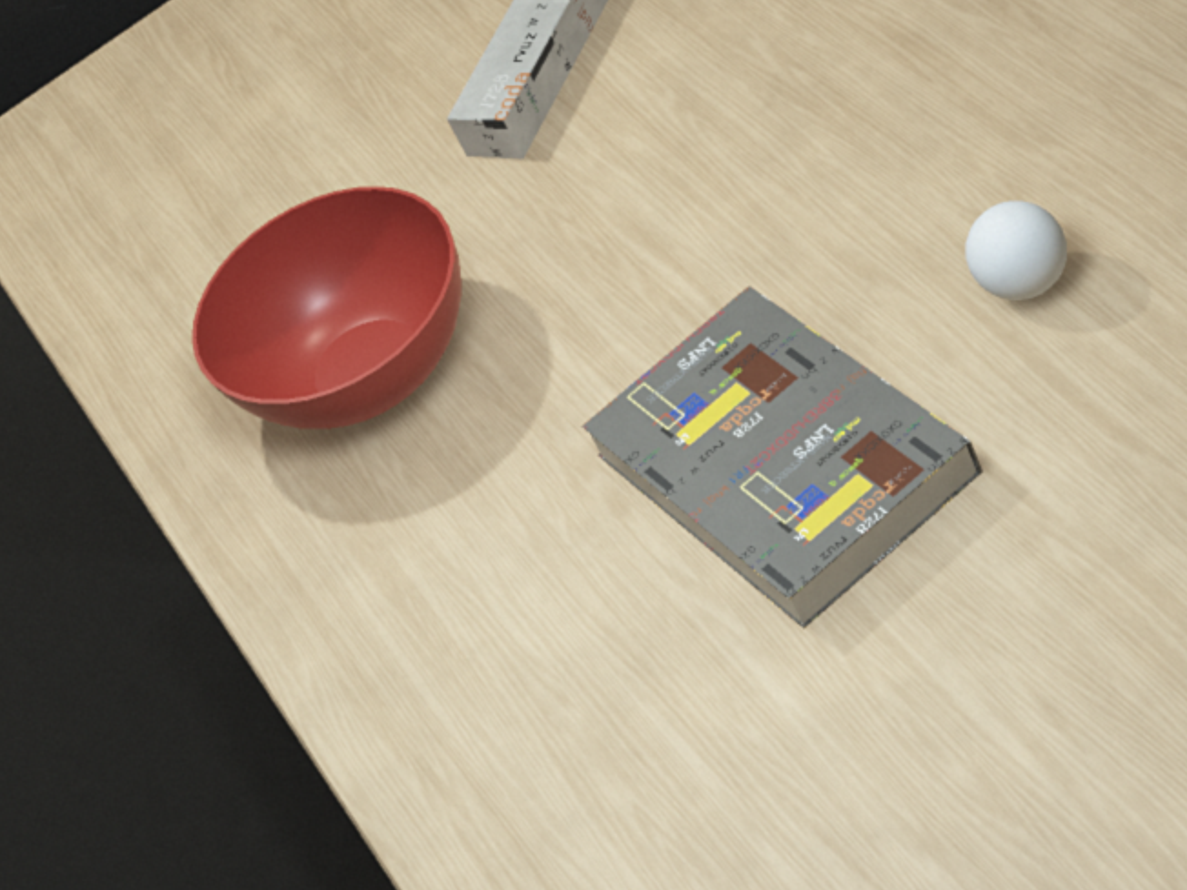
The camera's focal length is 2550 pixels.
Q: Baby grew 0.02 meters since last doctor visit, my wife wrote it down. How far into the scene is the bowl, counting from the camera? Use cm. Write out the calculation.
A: Physical size ≈ 17.7 cm
Opposite edges: (195, 357), (459, 269)
Size in the image = sqrt((459 - 195)^2 + (357 - 269)^2) = 278 px
Depth = focal length * physical size / size in the image = 2550 * 17.7 / 278 = 162.4 cm
